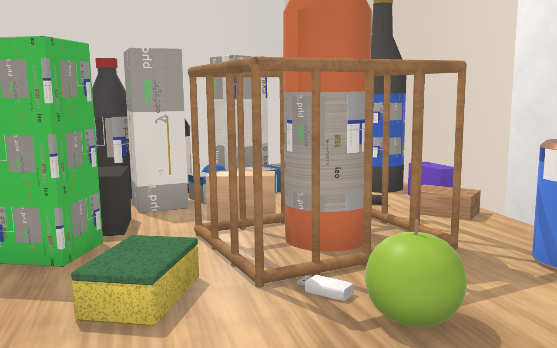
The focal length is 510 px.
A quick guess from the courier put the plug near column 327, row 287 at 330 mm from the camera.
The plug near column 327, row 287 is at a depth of 384 mm.
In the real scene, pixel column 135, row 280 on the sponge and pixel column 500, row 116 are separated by 4367 mm, point to point.
